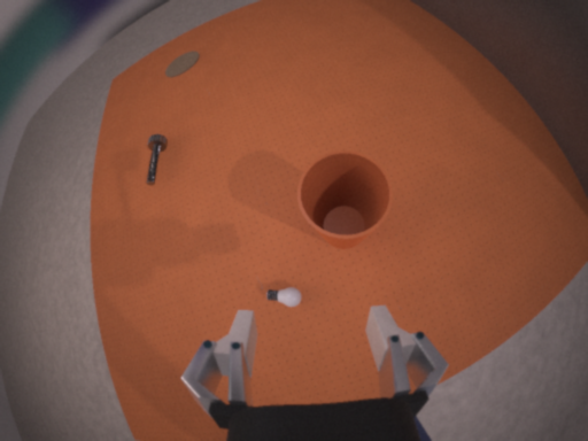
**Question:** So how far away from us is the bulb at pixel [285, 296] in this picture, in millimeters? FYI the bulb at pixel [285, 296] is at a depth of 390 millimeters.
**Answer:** 390

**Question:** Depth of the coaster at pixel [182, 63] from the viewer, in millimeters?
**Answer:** 710

